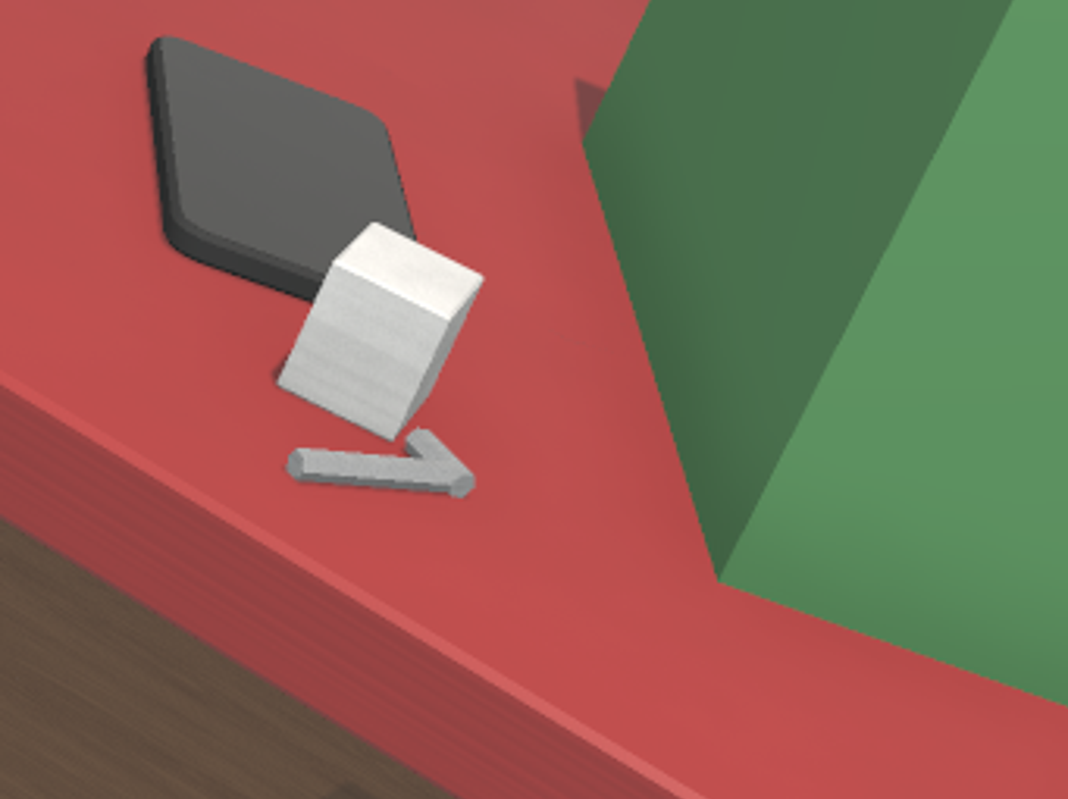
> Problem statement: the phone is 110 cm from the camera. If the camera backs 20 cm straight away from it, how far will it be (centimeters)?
130 cm
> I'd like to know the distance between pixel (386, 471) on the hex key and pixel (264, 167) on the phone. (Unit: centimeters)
18 cm
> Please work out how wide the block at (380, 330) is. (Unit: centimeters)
4 cm
